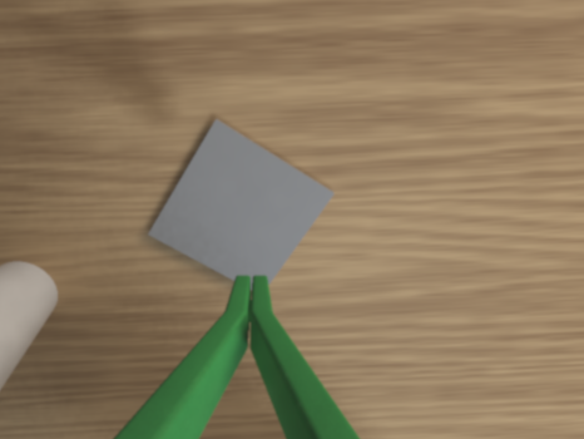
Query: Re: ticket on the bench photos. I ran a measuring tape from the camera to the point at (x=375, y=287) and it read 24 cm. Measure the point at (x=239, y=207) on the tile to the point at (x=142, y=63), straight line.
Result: Straight line: 9.3 cm.
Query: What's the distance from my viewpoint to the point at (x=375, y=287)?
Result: It's 24 cm, as stated.
